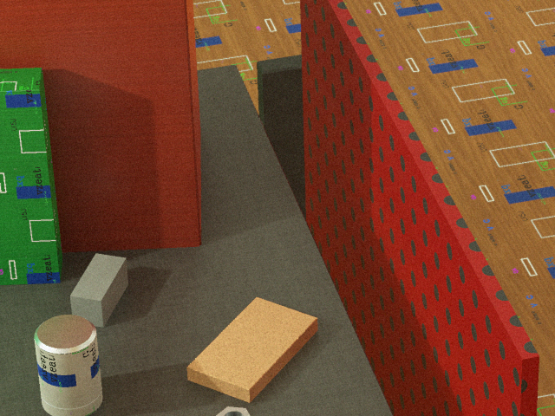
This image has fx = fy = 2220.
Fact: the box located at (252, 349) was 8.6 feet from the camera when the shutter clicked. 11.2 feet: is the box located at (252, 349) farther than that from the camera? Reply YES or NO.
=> NO
